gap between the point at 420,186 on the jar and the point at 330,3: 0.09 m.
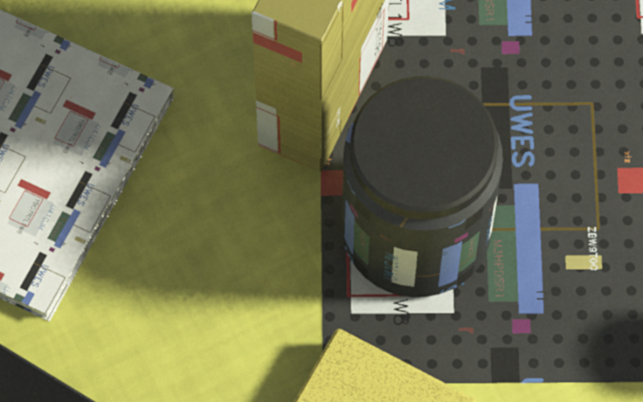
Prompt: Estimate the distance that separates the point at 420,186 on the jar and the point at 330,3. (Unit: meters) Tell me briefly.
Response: 0.09 m, going by the figure you gave.

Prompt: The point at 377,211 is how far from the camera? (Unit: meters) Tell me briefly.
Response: Depth: 1.22 m.

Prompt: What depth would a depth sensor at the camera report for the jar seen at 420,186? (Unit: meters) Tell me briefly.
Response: That's 1.21 m.

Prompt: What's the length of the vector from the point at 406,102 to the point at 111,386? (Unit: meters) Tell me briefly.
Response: Straight line: 0.2 m.

